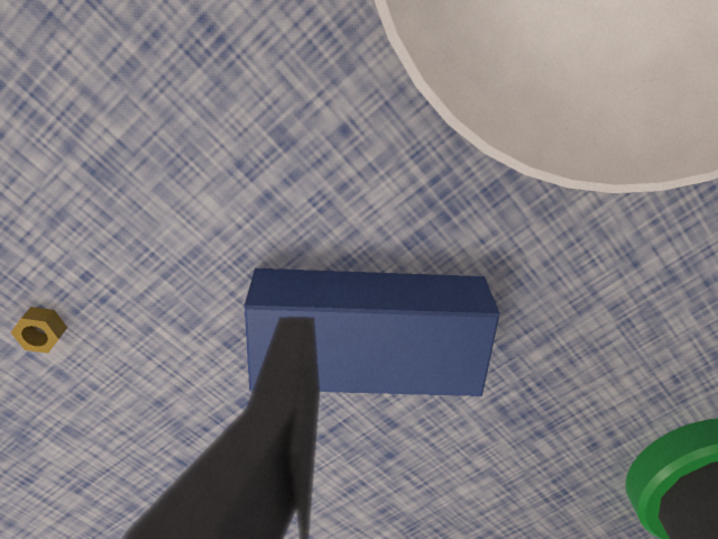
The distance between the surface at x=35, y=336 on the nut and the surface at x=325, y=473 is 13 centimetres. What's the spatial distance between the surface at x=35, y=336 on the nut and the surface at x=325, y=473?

13 centimetres

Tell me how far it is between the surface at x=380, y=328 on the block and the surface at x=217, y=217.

around 7 centimetres

